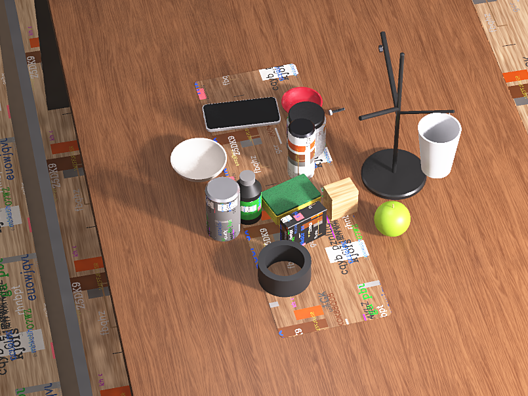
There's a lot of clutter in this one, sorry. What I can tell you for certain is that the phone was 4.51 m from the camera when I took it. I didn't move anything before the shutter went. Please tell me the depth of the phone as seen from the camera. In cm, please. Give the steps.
Depth ≈ 451.0 cm (from the question)
No estimate is needed, so the answer is 451.0 cm.
